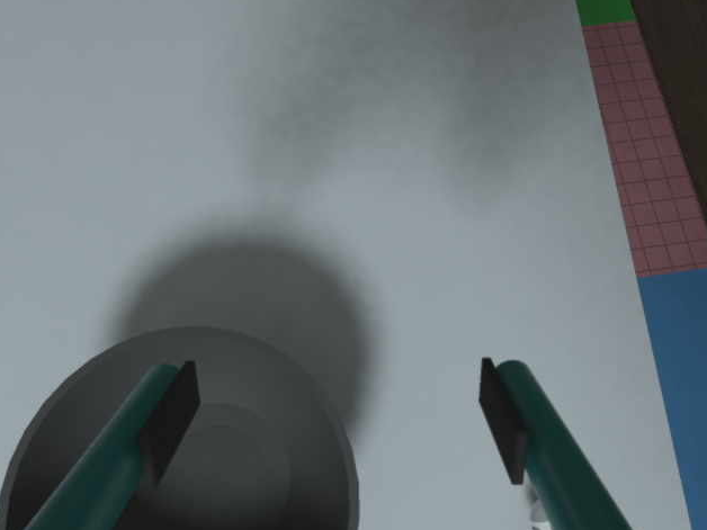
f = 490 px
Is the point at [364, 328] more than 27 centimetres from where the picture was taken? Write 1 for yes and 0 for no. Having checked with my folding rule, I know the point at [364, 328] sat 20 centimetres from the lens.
0

